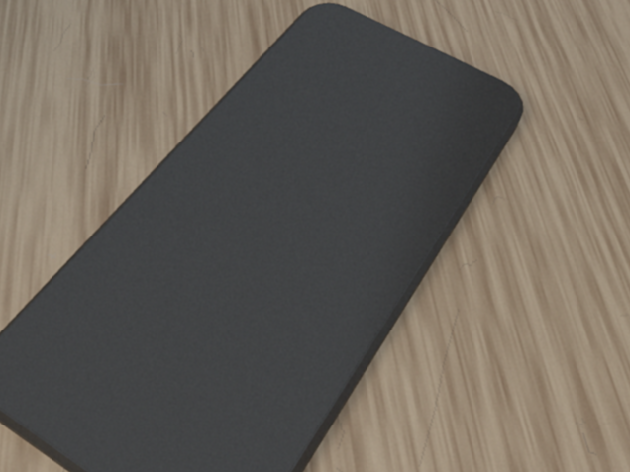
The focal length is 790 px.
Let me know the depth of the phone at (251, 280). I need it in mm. 198 millimetres
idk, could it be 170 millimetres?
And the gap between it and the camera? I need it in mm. 198 millimetres
